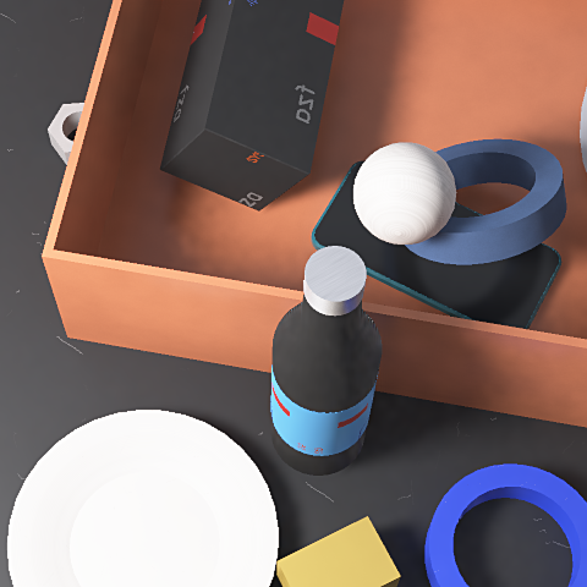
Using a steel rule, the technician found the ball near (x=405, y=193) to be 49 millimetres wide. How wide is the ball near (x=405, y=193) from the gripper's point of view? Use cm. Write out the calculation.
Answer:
Actual size ≈ 4.9 cm (from the question)
No estimate is needed, so the answer is 4.9 cm.
